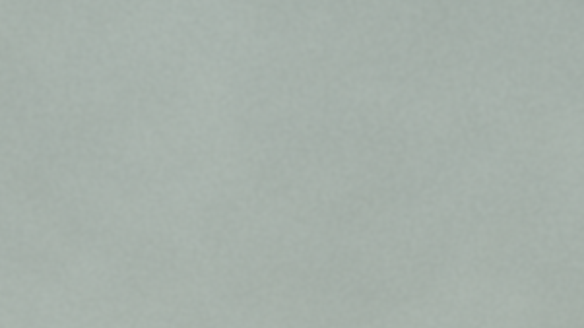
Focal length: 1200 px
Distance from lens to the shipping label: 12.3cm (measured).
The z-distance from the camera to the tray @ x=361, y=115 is 16.6cm.
